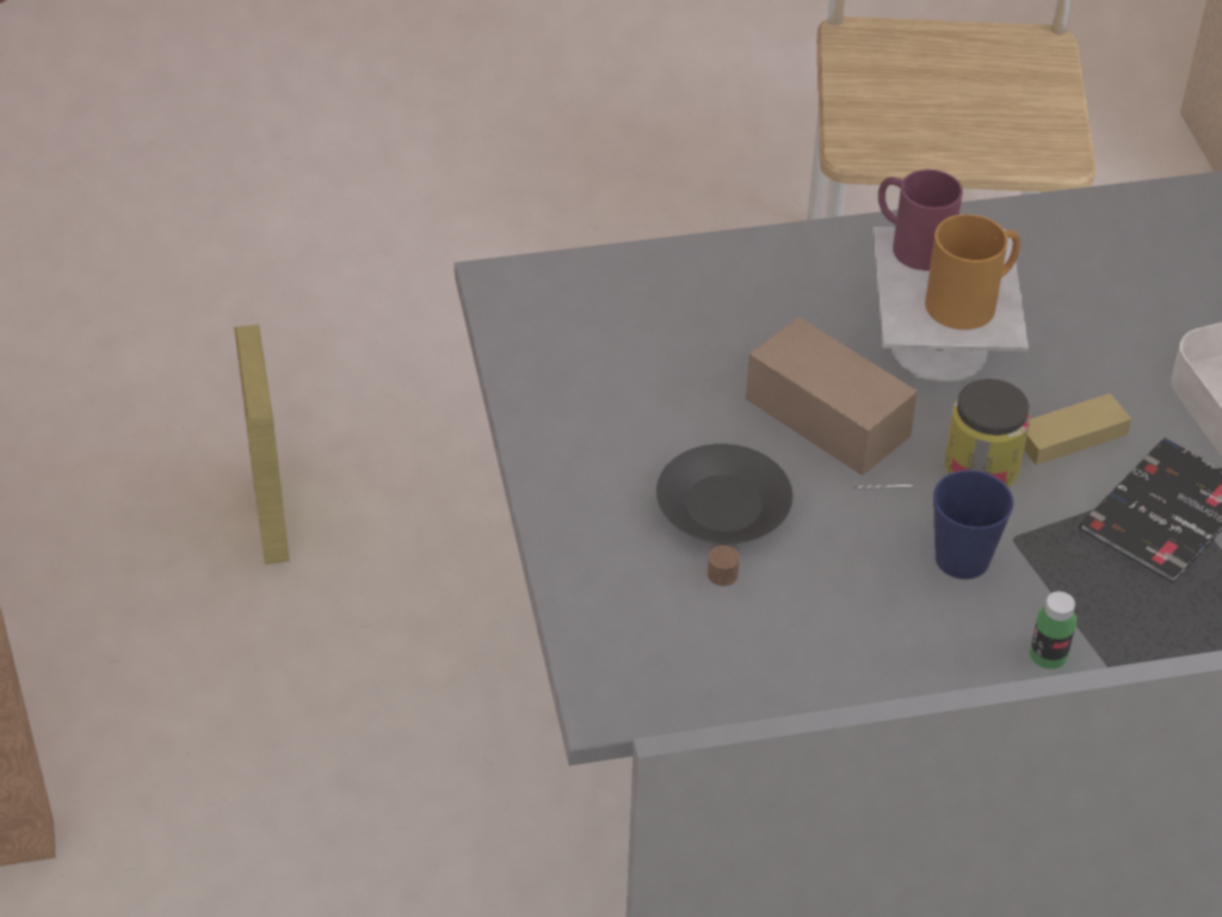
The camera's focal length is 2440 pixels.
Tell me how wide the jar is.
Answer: approx. 0.09 metres
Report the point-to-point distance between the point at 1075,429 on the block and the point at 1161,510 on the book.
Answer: approx. 0.14 metres
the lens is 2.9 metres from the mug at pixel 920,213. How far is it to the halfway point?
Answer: 1.45 metres
